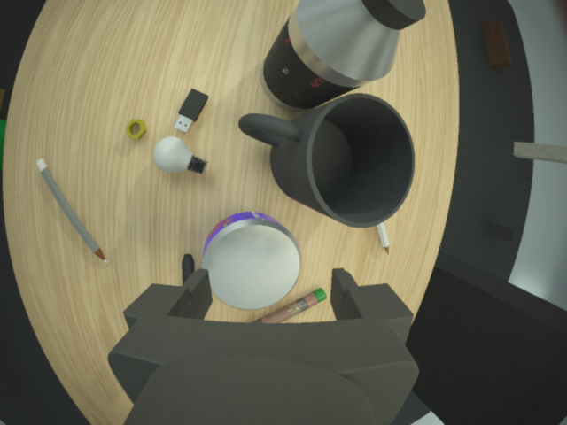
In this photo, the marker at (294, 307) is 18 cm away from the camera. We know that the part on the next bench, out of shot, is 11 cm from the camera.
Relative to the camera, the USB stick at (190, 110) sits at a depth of 13 cm.
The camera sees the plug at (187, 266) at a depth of 14.8 cm.
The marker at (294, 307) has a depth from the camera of 18 cm.
